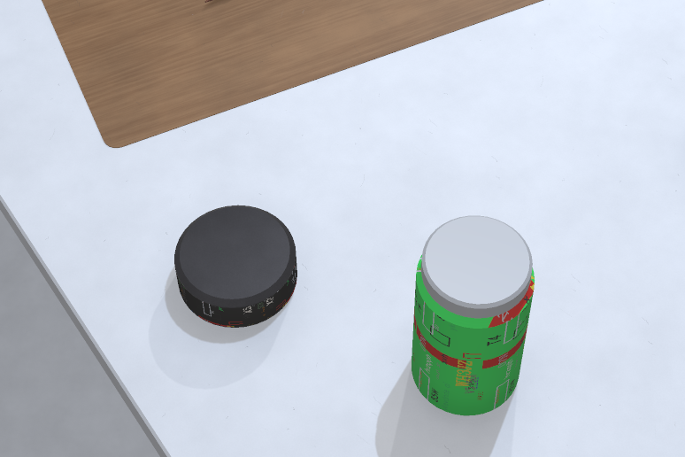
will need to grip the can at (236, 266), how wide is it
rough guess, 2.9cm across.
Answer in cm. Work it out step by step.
Distance from the camera ≈ 101.5 cm
Opposite edges: (174, 266), (296, 266)
Size in pixels = 296 - 174 = 122 px
Focal length ≈ 1470 px
Actual size = distance from the camera · size in pixels / focal length = 101.5 · 122 / 1470 = 8.4 cm
